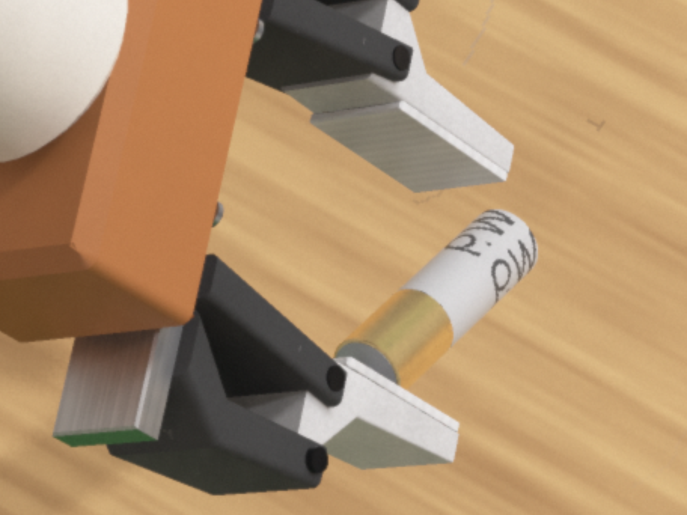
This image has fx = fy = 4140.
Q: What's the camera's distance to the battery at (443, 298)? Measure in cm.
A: 74.9
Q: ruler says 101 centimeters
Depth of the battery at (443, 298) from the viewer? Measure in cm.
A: 101
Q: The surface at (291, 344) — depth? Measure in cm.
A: 94.9
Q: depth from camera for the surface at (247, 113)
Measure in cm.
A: 119.6
